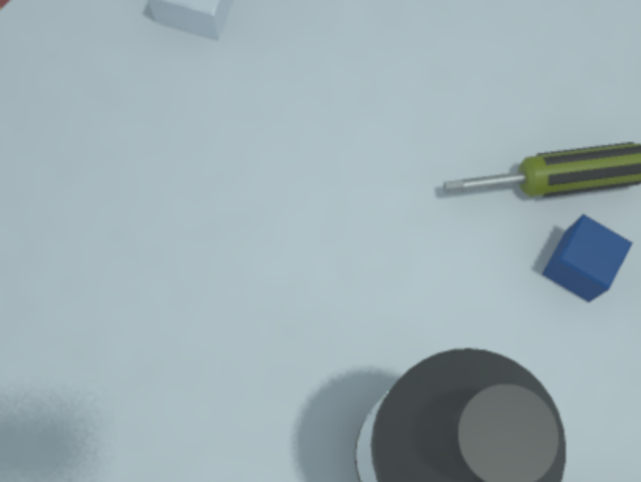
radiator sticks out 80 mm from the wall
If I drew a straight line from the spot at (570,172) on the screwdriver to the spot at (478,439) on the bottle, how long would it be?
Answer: Measured in 3D, the distance from the spot at (570,172) on the screwdriver to the spot at (478,439) on the bottle is 223 mm.
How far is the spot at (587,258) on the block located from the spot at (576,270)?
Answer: In the real scene, the spot at (587,258) on the block and the spot at (576,270) are separated by 9 mm, point to point.
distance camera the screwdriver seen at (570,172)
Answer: The depth of the screwdriver seen at (570,172) is 387 mm.
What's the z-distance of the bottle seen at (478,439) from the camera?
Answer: Relative to the camera, the bottle seen at (478,439) sits at a depth of 206 mm.
